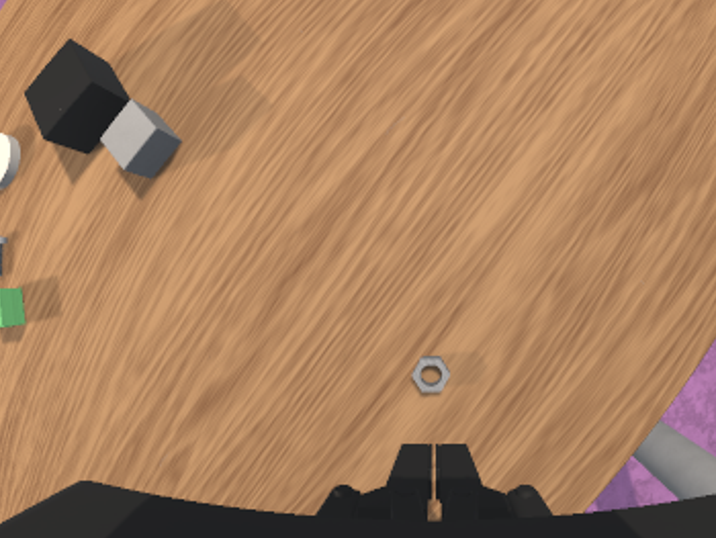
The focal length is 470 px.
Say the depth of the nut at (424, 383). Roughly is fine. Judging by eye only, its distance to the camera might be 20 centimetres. 27 centimetres
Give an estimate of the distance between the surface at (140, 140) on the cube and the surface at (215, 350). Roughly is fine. 14 centimetres
